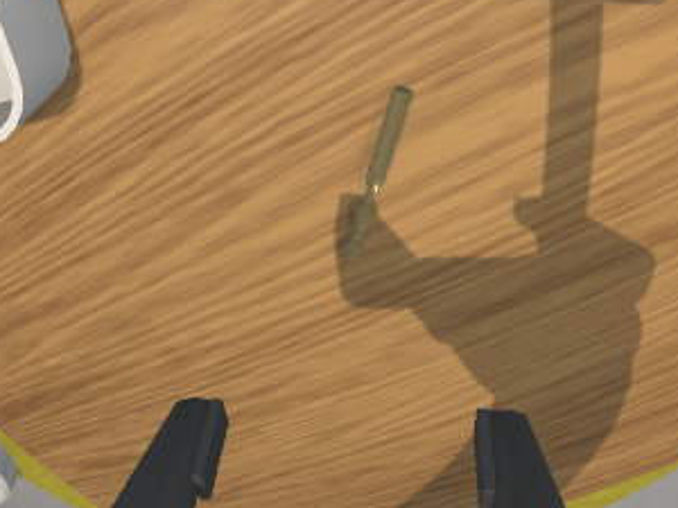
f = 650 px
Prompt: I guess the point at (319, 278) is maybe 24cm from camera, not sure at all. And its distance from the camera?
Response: Roughly 27.1cm.

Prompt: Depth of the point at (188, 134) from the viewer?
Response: Roughly 23.4cm.

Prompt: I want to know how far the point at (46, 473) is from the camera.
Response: Roughly 40.2cm.

